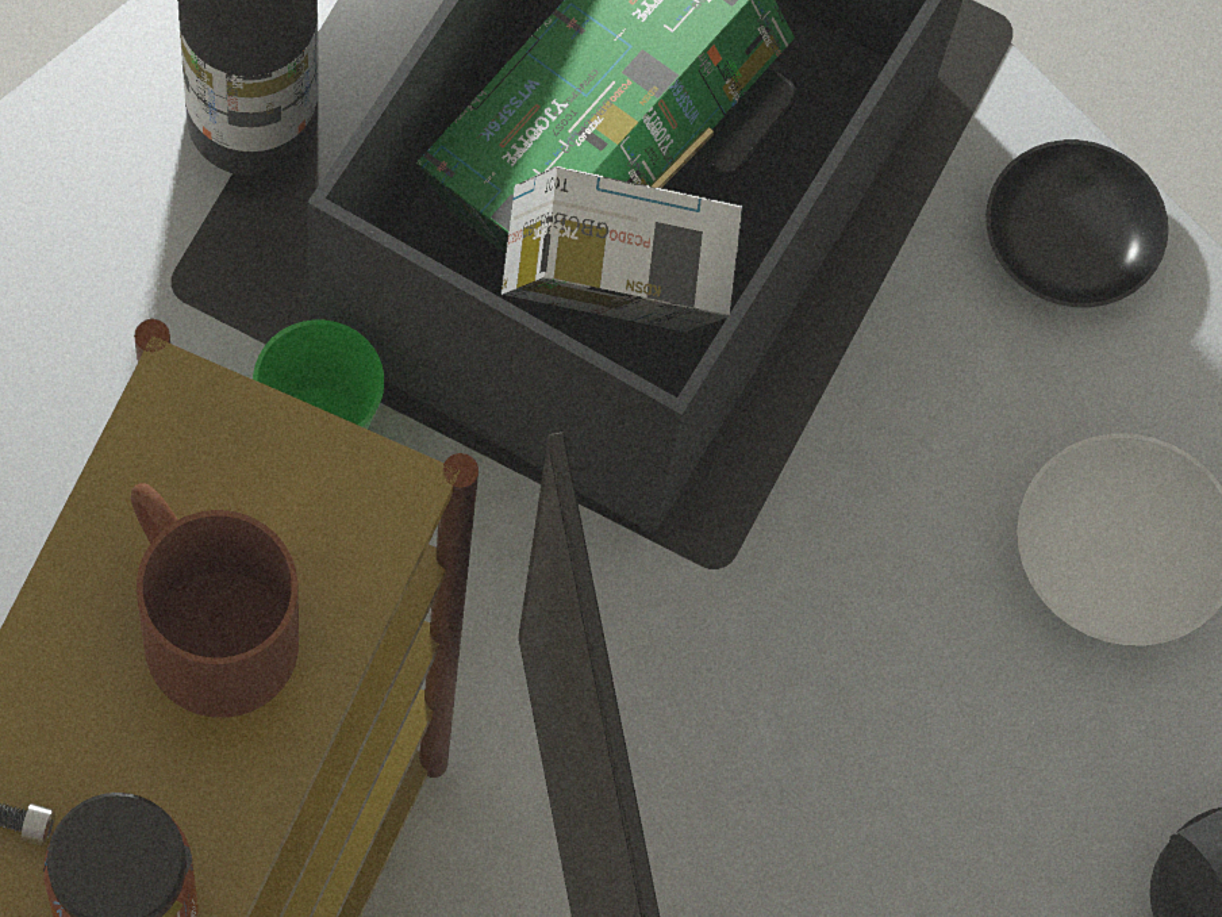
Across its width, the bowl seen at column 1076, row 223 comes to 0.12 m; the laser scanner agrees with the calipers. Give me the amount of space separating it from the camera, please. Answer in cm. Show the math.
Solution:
Actual size ≈ 12.0 cm, as given
Endpoints: (990, 194), (1164, 252)
Size in the image = √((1164 - 990)² + (252 - 194)²) = 183 px
Focal length ≈ 4040 px
Depth = focal length × actual size / size in the image = 4040 × 12.0 / 183 = 264.9 cm
